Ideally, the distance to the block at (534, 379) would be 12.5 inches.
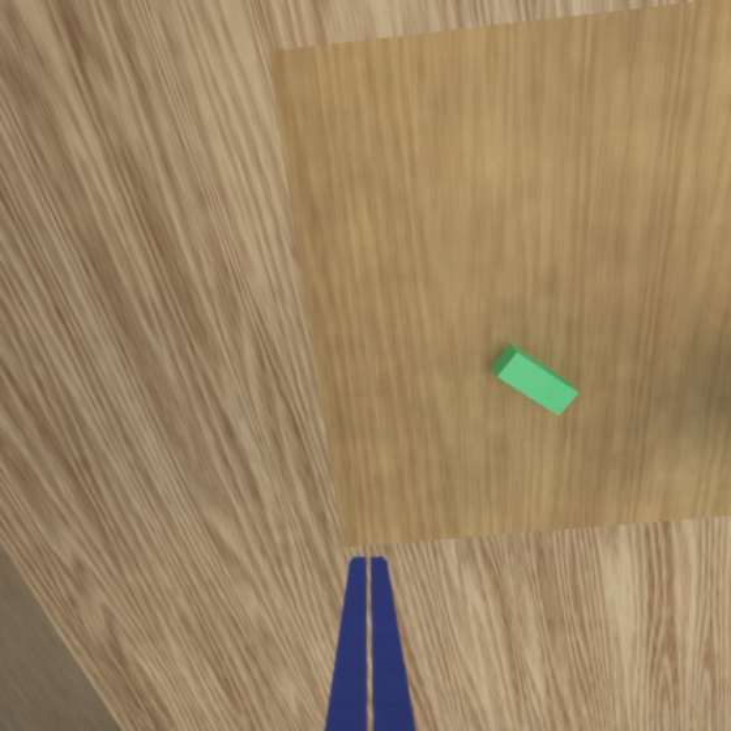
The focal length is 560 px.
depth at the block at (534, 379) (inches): 13.6
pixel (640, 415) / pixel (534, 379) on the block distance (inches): 3.4
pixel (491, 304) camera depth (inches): 13.5
